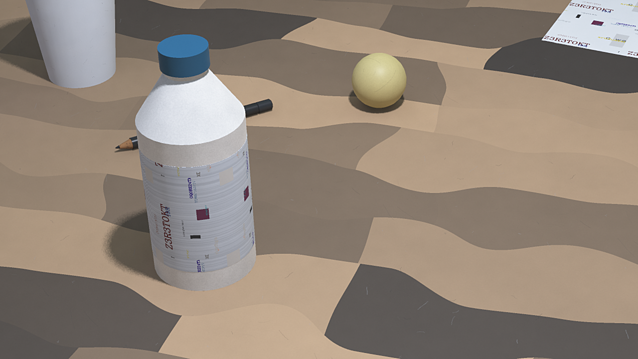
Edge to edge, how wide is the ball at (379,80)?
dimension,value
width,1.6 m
Roughly 1.6 inches. The 1.6 m figure must have the wrong number or unit.

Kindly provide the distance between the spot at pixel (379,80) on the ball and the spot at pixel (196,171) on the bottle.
Around 9.8 inches.

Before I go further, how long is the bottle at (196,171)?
Around 6.4 inches.

